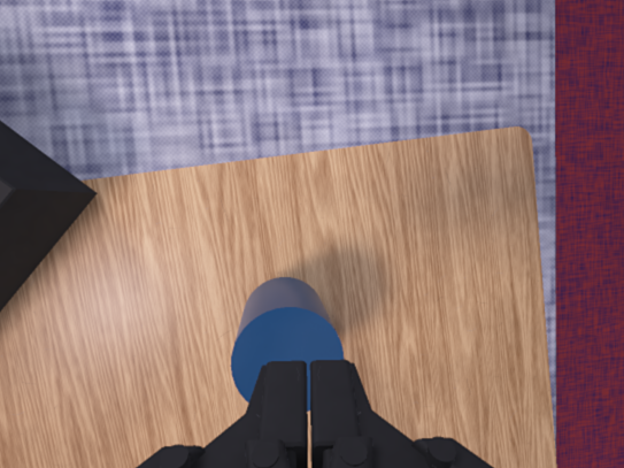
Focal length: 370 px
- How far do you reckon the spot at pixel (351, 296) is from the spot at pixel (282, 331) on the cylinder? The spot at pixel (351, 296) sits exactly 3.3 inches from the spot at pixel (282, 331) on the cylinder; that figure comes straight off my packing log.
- 3.3 inches
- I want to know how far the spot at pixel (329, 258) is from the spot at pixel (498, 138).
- 5.5 inches
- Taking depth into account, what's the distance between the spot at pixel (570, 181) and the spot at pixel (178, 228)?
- 46 inches
